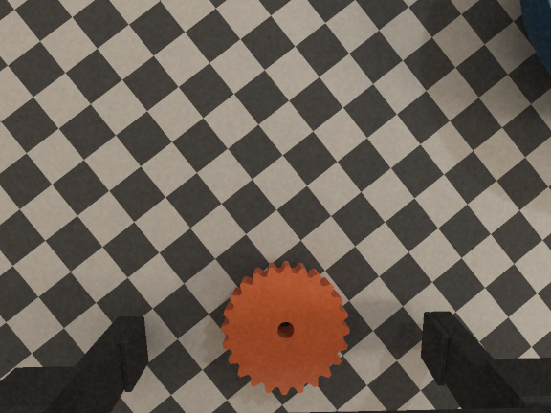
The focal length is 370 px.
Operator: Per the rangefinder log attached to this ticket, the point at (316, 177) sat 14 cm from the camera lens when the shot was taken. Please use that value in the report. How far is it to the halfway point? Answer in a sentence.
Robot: That would be 7 cm.
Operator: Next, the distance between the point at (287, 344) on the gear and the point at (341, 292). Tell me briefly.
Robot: 2.9 cm
